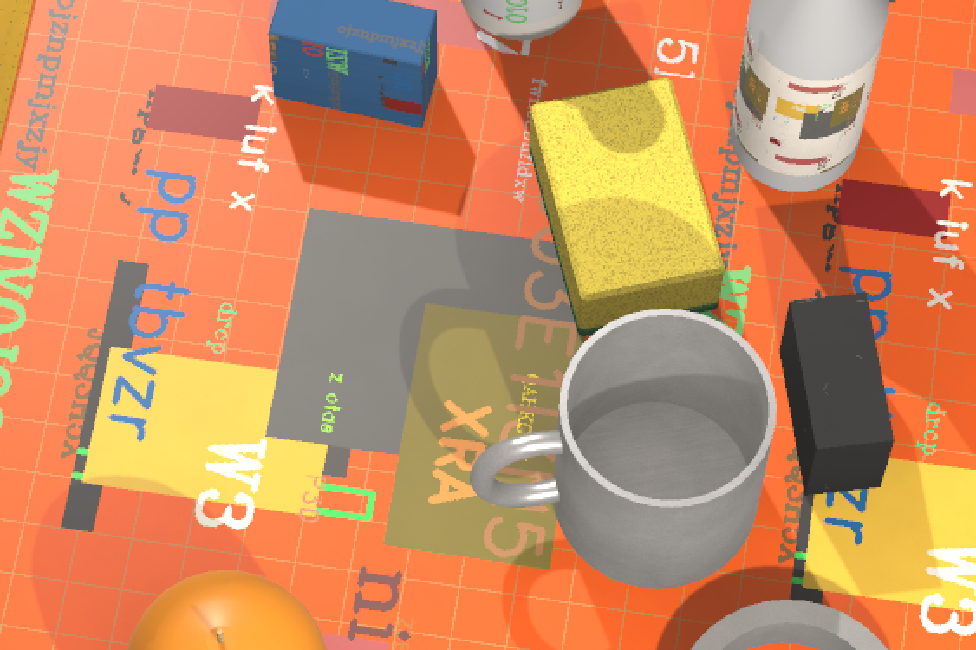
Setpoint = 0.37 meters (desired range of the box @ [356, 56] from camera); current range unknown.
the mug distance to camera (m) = 1.49
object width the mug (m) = 0.1
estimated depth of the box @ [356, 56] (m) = 1.51
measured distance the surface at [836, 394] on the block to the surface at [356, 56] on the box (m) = 0.25
